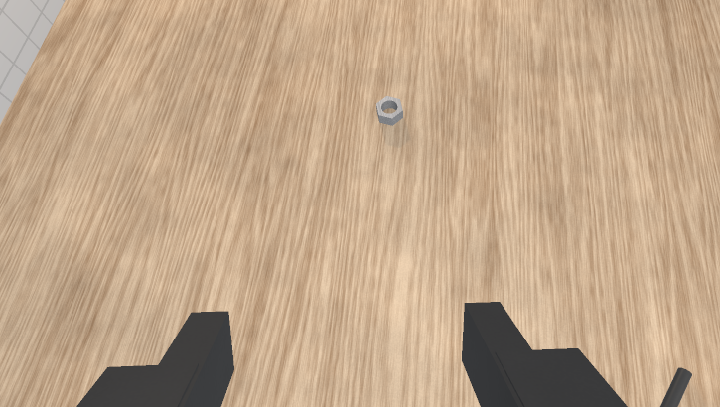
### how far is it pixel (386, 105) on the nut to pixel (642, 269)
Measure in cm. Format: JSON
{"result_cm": 18.1}

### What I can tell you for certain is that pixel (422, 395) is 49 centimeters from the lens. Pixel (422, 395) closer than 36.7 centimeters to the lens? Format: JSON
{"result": false}

